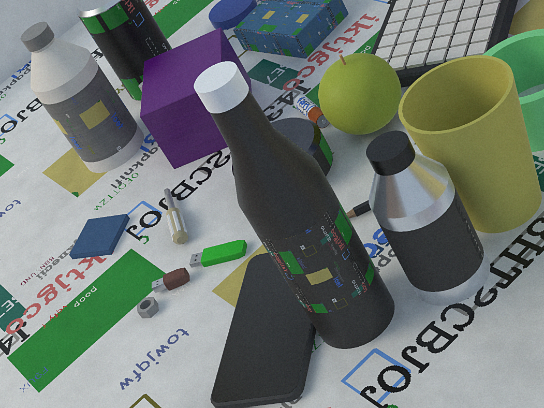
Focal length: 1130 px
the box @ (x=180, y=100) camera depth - 104.2 centimeters.
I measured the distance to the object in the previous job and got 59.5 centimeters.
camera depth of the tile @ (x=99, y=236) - 105 centimeters.
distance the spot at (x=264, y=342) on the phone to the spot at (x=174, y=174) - 28.8 centimeters.
